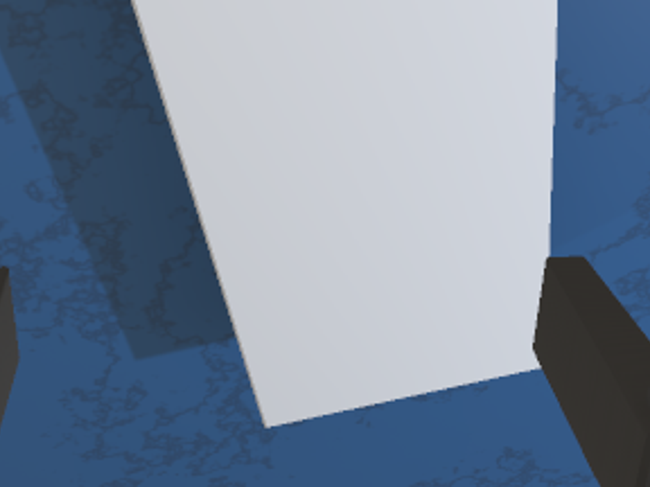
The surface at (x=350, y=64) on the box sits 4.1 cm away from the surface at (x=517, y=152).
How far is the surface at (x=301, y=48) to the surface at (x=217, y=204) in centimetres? 3.7 centimetres
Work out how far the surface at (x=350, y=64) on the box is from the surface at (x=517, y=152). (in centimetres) 4.1 centimetres
